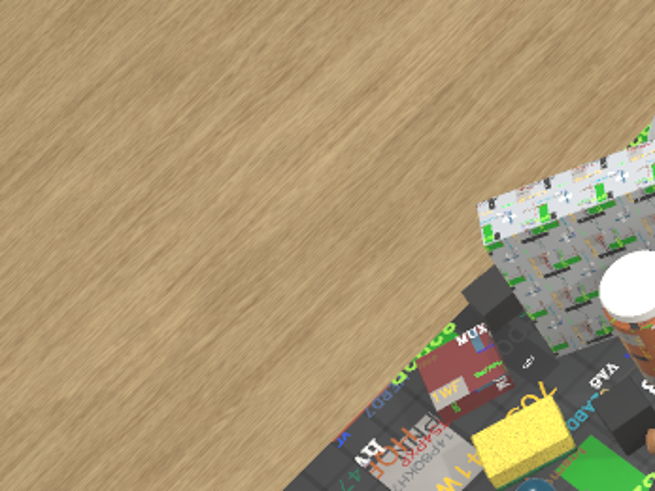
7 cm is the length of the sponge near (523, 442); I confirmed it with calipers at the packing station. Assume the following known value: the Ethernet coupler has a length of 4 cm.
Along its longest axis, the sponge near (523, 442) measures 7 cm.
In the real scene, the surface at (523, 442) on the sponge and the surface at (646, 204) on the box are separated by 21 cm, point to point.
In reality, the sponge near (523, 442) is 5 cm wide.
